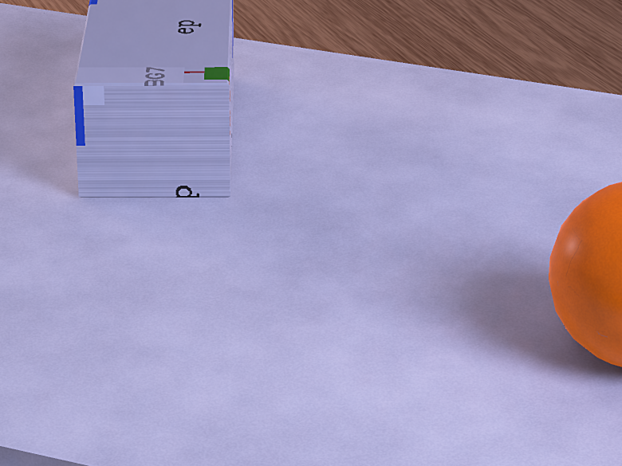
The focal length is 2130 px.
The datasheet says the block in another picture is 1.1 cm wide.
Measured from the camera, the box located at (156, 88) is 76.5 cm away.
